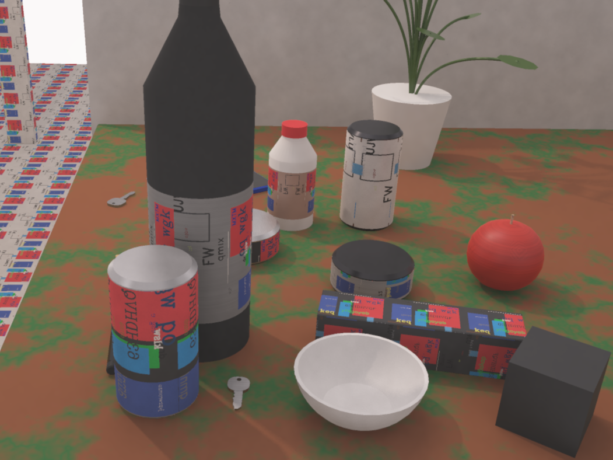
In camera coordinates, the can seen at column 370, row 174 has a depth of 85.1 centimetres.
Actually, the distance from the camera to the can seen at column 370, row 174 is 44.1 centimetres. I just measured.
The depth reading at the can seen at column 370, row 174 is 44.1 centimetres.
